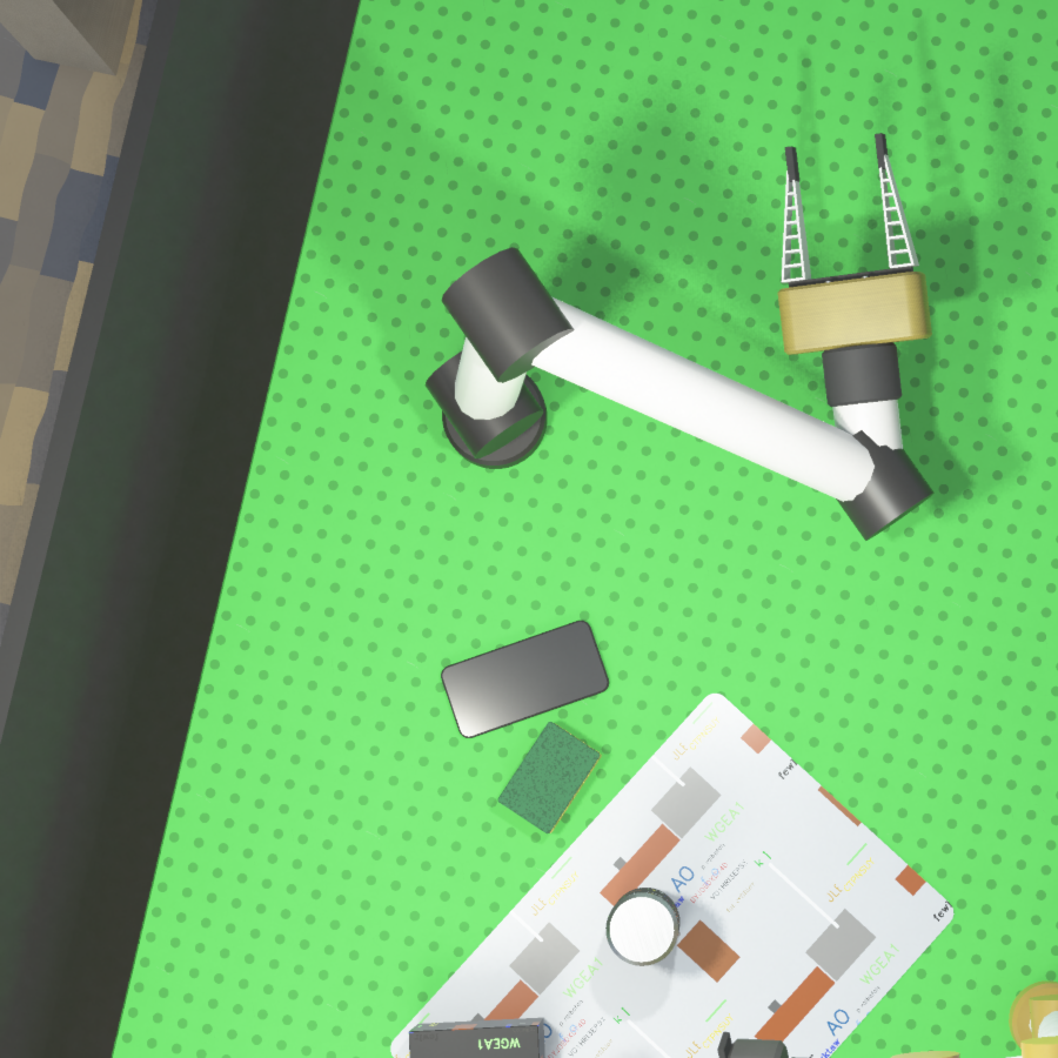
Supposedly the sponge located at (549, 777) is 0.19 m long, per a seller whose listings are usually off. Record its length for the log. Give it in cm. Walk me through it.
Depth ≈ 235.1 cm
Opposite edges: (523, 817), (575, 737)
Size in pixels = √((575 − 523)² + (817 − 737)²) = 95 px
Focal length ≈ 2490 px
Actual size = depth × size in pixels ÷ focal length = 235.1 × 95 ÷ 2490 = 9.0 cm
